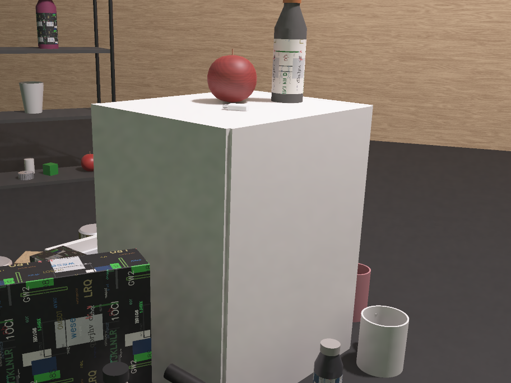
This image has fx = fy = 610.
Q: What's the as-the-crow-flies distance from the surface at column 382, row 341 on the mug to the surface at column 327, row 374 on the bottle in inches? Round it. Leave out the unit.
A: 7
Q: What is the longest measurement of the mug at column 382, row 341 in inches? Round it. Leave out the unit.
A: 5
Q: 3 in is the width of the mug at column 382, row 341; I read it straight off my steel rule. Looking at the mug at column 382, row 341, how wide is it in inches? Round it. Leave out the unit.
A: 3
